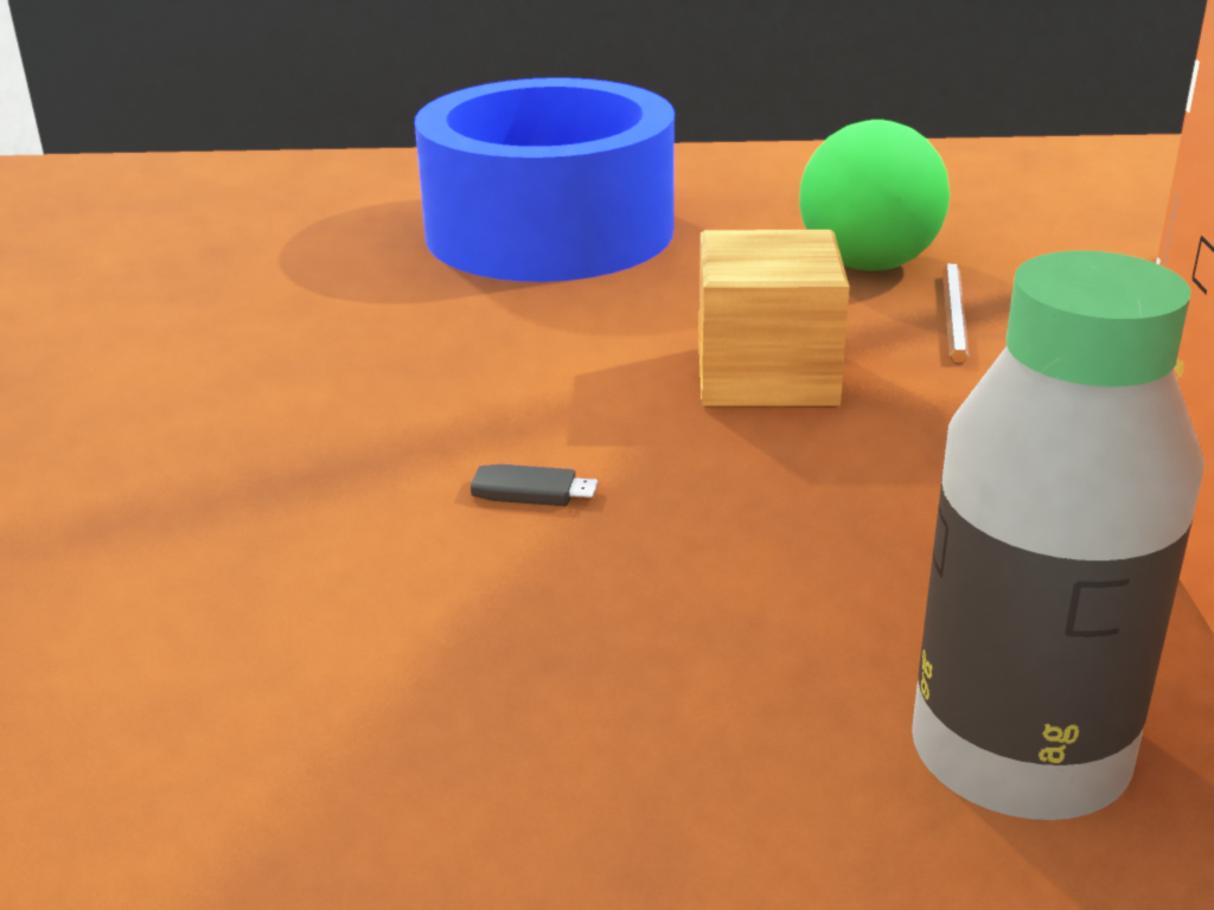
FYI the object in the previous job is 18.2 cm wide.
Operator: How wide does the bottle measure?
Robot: My estimate is 4.5 cm.
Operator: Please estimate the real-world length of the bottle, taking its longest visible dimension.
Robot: It measures roughly 11.4 cm.
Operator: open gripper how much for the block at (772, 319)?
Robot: roughly 4.4 cm
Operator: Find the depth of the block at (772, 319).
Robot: Roughly 42 cm.
